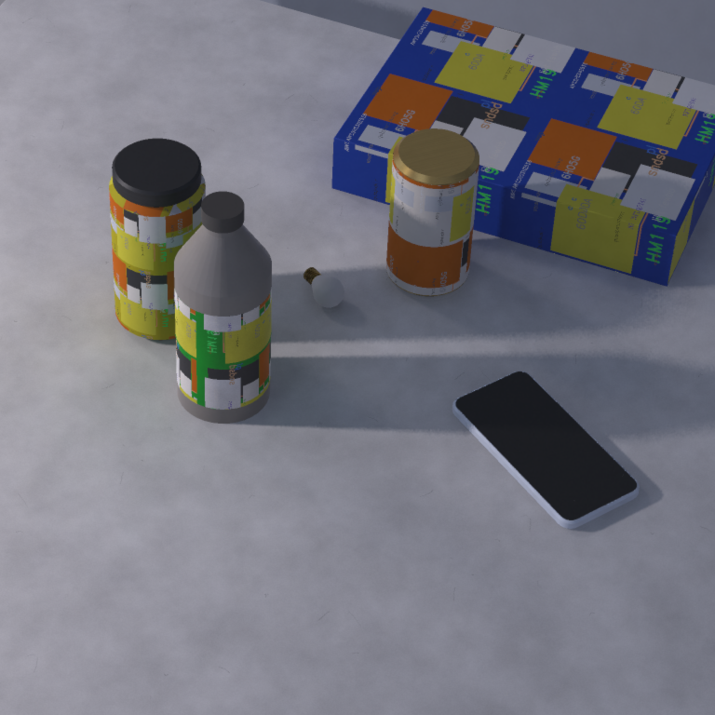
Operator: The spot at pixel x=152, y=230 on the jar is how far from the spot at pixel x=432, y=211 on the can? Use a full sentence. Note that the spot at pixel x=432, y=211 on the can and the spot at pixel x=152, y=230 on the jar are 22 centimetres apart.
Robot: Going straight from the spot at pixel x=432, y=211 on the can to the spot at pixel x=152, y=230 on the jar covers 22 centimetres.
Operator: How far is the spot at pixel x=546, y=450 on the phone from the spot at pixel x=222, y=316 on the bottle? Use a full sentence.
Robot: The direct distance between the spot at pixel x=546, y=450 on the phone and the spot at pixel x=222, y=316 on the bottle works out to 26 centimetres.
